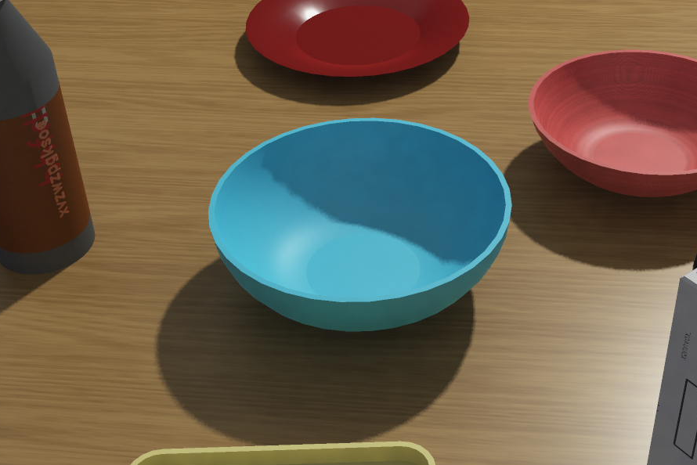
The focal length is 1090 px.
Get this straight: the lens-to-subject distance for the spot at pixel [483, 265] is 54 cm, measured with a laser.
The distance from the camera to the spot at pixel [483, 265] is 54 cm.
